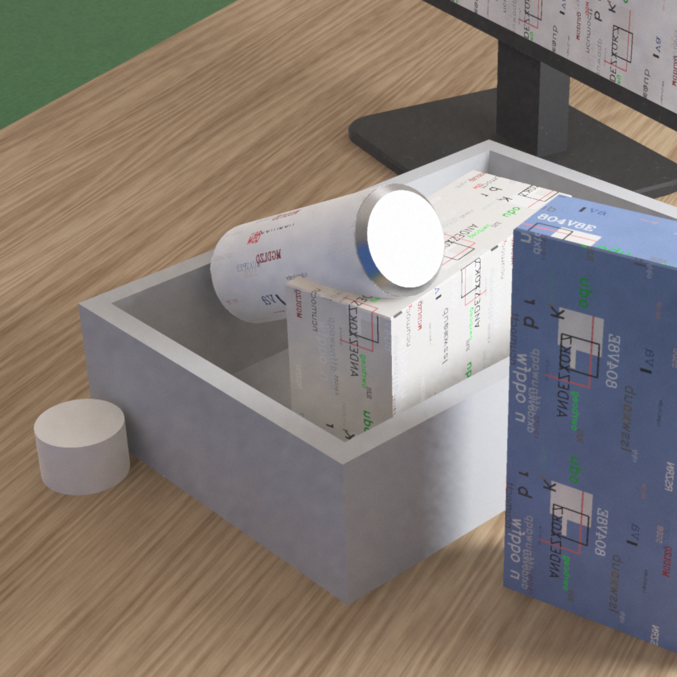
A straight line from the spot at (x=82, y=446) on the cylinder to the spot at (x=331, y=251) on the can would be 156 mm long.
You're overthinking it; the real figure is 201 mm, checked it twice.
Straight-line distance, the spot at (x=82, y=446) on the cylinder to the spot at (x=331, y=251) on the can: 201 mm.
